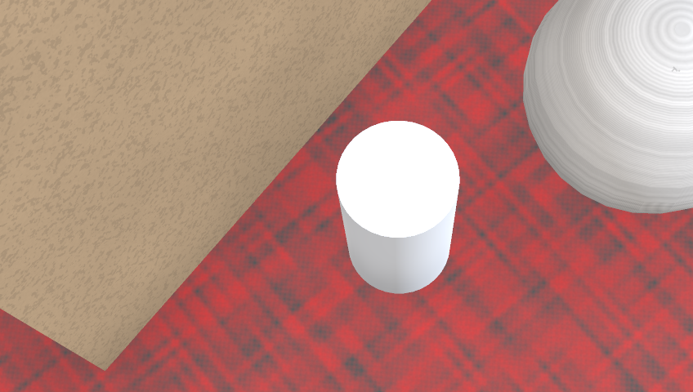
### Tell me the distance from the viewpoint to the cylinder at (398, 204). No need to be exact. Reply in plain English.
It's 0.28 m away.

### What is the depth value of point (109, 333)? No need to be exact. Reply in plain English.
That's 0.32 m.

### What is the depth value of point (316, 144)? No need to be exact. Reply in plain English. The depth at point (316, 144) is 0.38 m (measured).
It's 0.38 m away.

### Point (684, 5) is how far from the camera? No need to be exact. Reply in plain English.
The camera is 0.31 m from point (684, 5).

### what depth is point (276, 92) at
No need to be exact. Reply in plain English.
The camera is 0.33 m from point (276, 92).

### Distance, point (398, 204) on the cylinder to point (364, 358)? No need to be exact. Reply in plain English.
Straight line: 0.08 m.

